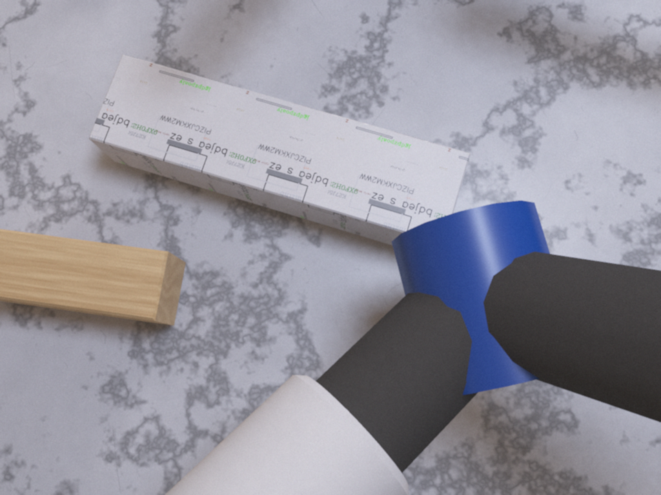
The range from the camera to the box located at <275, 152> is 0.312 metres.
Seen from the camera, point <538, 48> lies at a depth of 0.358 metres.
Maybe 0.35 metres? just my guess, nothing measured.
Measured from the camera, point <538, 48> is 0.358 metres away.
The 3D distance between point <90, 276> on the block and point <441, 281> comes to 0.175 metres.
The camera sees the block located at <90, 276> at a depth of 0.306 metres.
